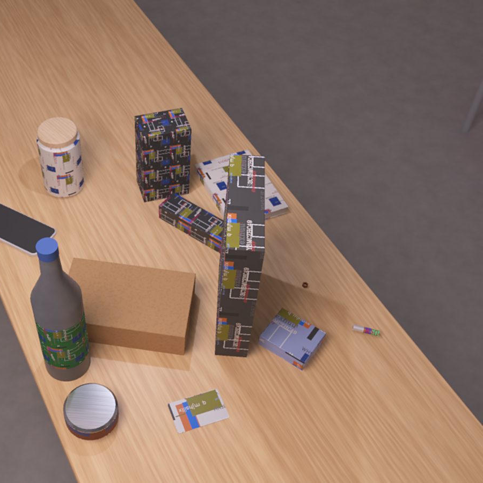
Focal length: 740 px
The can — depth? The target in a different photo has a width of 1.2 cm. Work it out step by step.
Physical size: about 8.4 cm
Edges: (63, 411), (118, 411)
Size in pixels = 118 - 63 = 55 px
Distance = focal length * physical size / size in pixels = 740 * 8.4 / 55 = 113.0 cm
